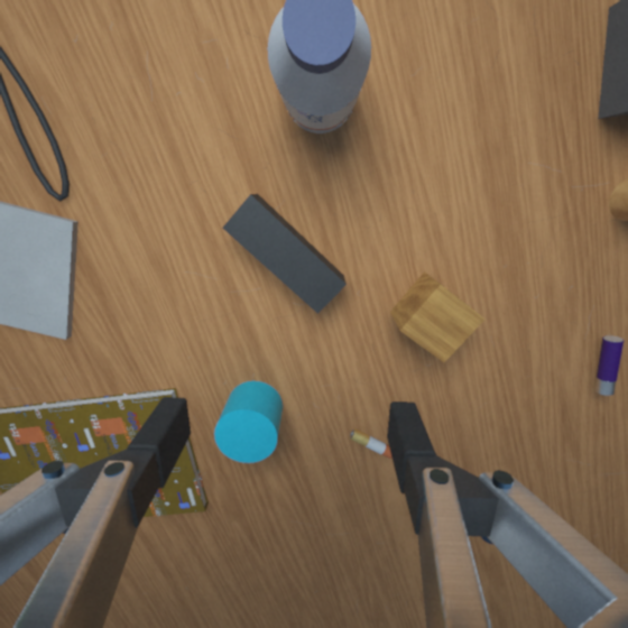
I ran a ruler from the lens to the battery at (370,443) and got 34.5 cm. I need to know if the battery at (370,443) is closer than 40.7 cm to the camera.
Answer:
Yes.
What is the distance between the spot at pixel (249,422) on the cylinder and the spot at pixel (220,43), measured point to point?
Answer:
27.5 cm
